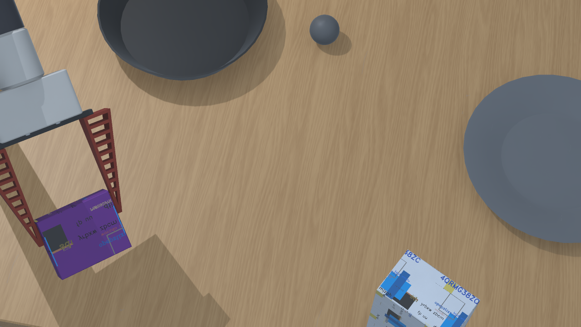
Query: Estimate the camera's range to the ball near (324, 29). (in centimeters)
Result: Around 135.2 centimeters.
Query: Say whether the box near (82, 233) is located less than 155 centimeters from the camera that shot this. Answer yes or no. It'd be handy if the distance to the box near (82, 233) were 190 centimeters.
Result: Yes.
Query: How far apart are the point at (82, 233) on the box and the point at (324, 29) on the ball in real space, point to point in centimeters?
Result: I get 48.5 centimeters.
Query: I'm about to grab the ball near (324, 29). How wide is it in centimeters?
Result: Approximately 4.2 centimeters.
